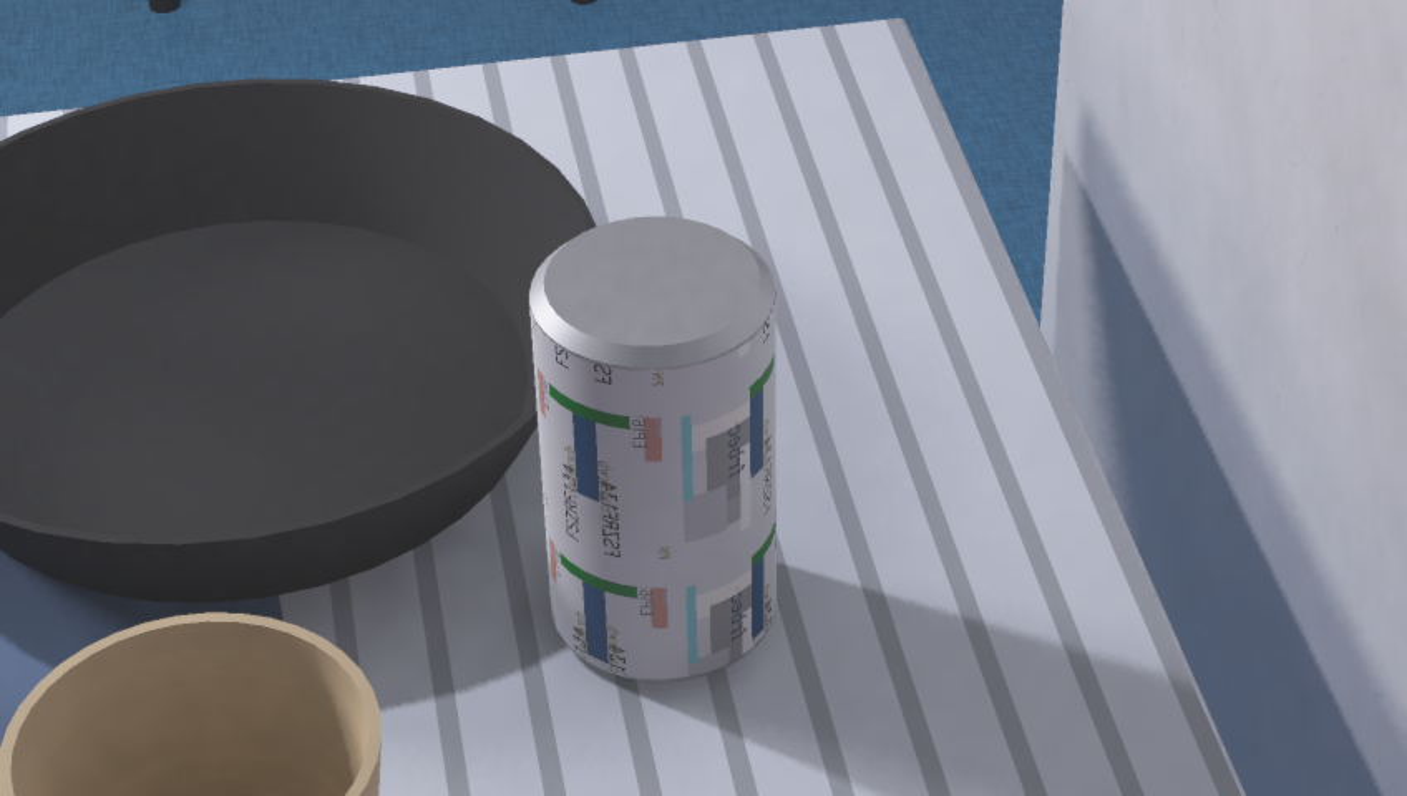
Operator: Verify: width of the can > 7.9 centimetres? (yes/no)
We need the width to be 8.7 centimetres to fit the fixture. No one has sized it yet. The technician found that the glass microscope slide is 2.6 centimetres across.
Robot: no
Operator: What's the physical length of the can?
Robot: ~13.3 centimetres
